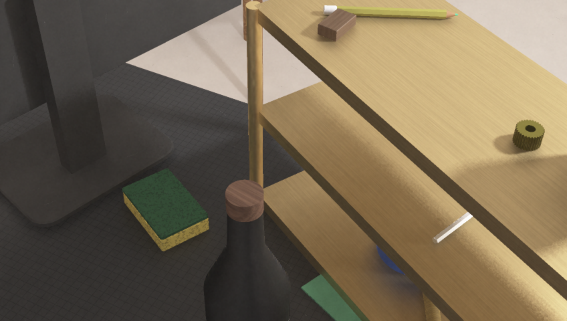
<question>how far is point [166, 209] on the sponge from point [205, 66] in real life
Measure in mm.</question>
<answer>1819</answer>
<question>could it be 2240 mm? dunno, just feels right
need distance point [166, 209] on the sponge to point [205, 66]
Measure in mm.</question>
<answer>1819</answer>
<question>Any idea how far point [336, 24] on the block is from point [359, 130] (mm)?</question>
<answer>154</answer>
